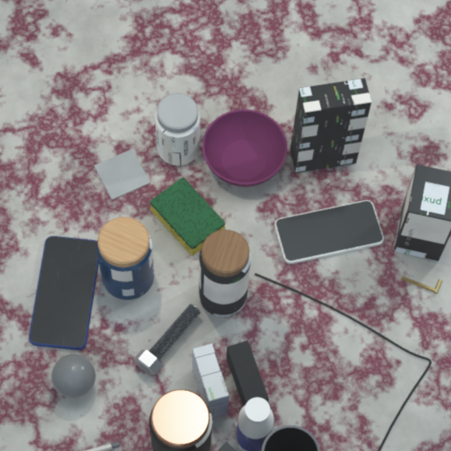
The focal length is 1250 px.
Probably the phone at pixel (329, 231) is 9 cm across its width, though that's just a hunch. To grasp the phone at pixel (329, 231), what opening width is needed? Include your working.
Distance from the camera ≈ 172.0 cm
Edge pixels: (324, 209), (333, 254)
Size in the image = √((333 - 324)² + (254 - 209)²) = 46 px
Actual size = distance from the camera × size in the image / focal length = 172.0 × 46 / 1250 = 6.3 cm
